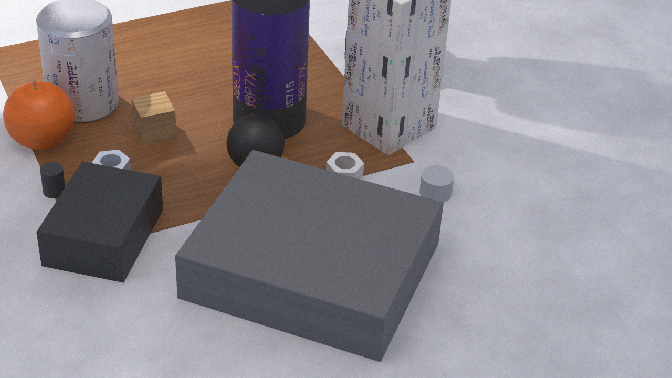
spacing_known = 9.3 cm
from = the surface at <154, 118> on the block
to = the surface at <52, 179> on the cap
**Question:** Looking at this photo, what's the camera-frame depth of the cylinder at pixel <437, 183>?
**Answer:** approx. 88.2 cm

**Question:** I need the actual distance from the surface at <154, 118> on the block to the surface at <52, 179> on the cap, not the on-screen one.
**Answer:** 9.3 cm

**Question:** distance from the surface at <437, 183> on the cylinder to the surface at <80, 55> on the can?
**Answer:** approx. 27.6 cm

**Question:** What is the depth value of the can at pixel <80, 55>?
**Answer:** approx. 90.3 cm

